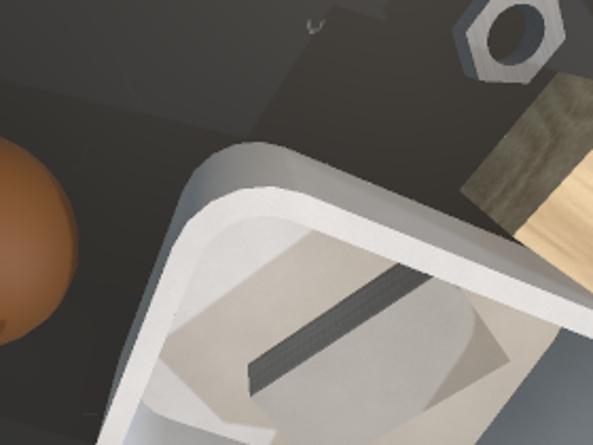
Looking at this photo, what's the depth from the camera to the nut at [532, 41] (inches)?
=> 8.4
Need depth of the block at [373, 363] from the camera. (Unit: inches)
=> 8.8
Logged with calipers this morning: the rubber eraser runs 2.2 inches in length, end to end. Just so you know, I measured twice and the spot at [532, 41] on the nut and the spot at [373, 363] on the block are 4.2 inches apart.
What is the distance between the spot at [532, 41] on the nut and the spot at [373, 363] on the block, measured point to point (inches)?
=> 4.2
